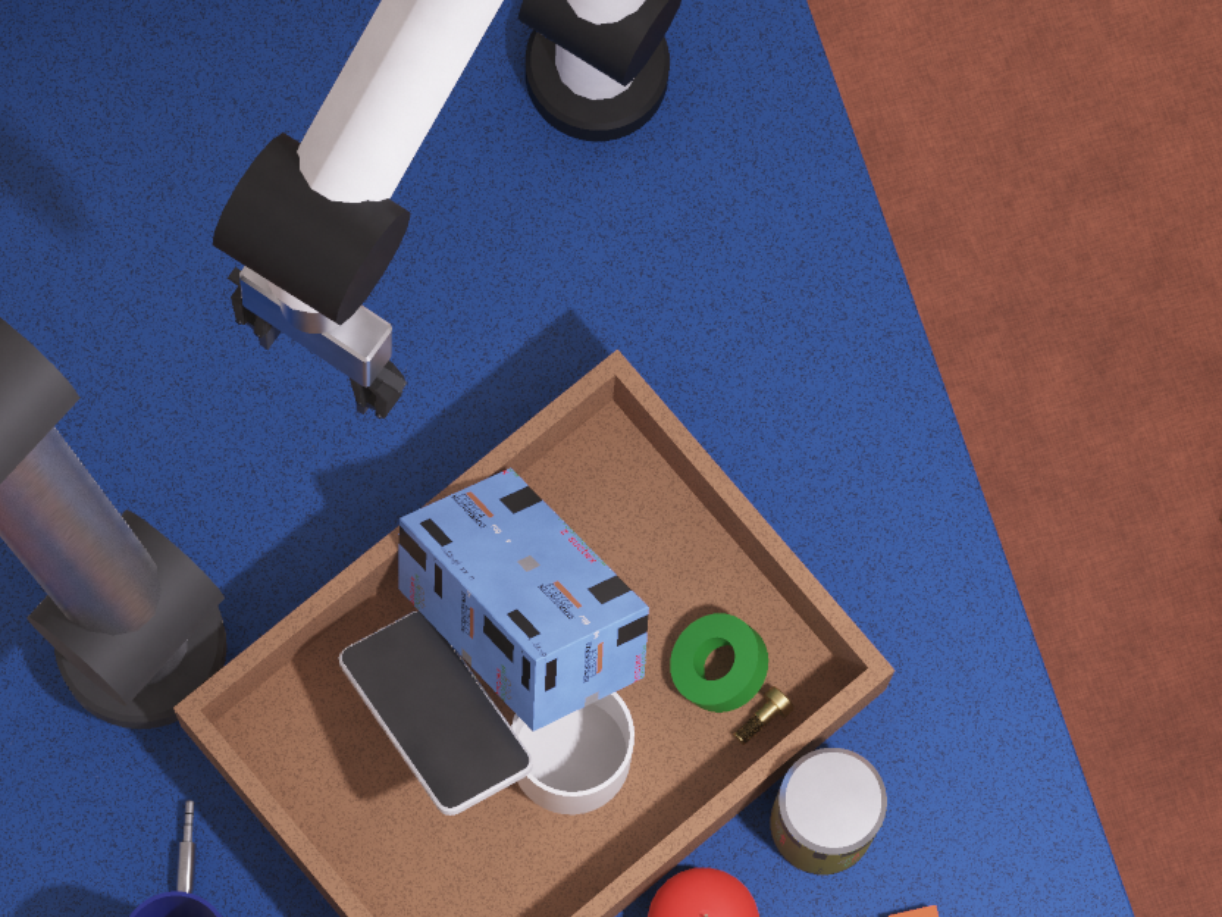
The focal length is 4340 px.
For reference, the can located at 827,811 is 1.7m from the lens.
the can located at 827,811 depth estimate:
1.7m
